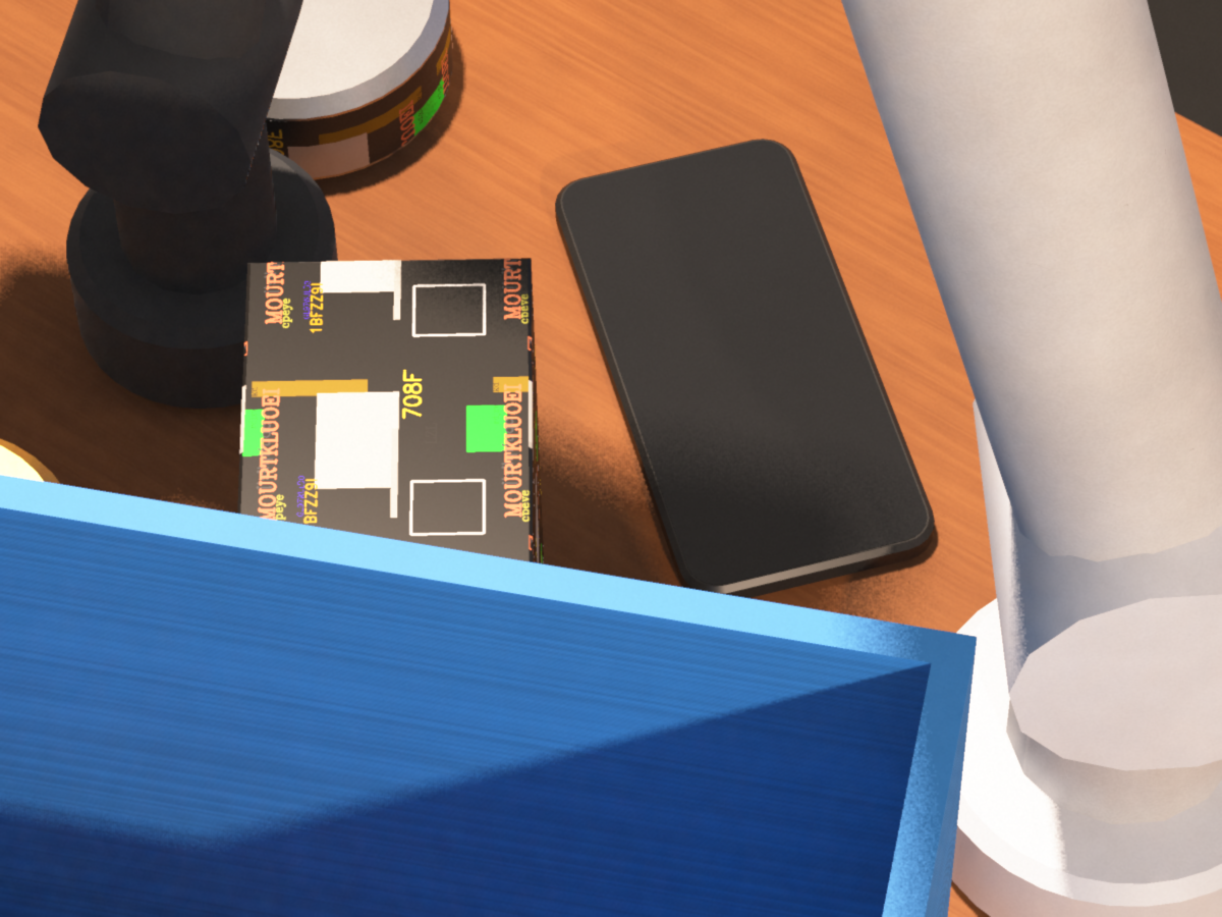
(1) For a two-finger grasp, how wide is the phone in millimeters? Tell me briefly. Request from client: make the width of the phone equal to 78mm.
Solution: About 70mm.
